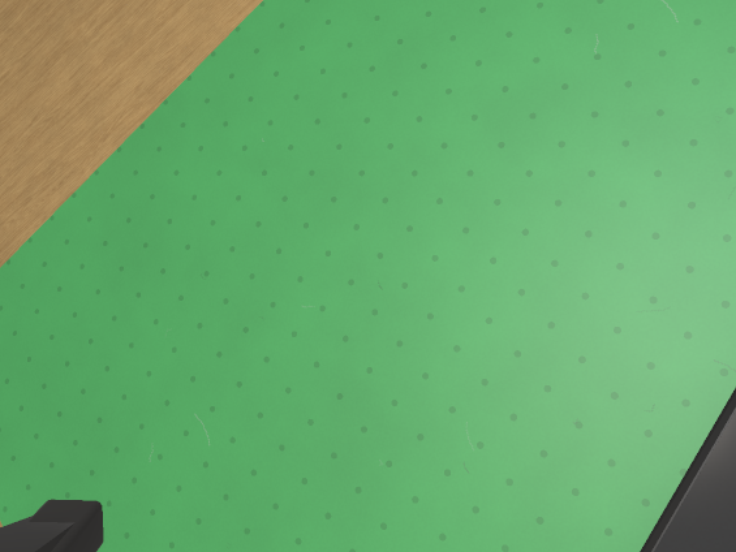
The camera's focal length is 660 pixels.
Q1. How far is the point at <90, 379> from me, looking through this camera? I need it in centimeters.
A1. That's 26.8 centimeters.

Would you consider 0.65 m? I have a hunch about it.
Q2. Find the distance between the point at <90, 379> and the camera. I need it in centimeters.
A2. About 26.8 centimeters.

